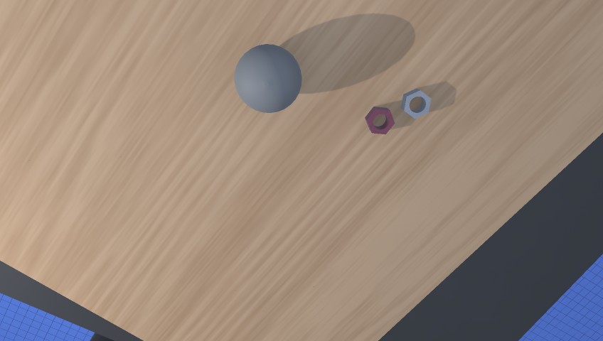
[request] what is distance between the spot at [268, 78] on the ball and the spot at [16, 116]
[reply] 17.3 centimeters.
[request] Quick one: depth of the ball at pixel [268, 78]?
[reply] 22.5 centimeters.
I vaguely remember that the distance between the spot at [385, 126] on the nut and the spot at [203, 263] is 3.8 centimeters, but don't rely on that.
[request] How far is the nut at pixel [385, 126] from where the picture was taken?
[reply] 27.2 centimeters.
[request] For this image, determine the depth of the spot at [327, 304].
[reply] 32.6 centimeters.
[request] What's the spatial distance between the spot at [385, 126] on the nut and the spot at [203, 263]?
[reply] 16.8 centimeters.
